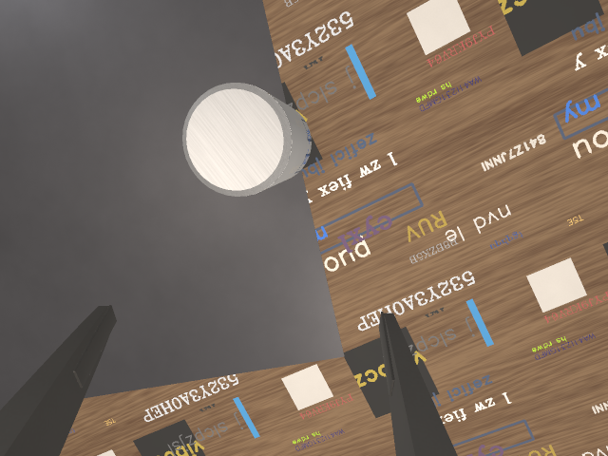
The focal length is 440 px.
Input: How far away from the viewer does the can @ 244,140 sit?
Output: 25 cm
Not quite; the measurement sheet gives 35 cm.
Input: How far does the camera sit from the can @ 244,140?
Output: 35 cm
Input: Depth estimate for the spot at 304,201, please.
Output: 52 cm
